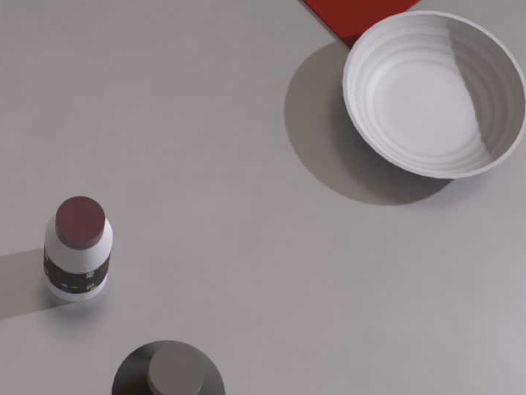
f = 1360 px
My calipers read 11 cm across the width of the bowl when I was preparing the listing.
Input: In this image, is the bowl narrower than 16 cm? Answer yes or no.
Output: yes
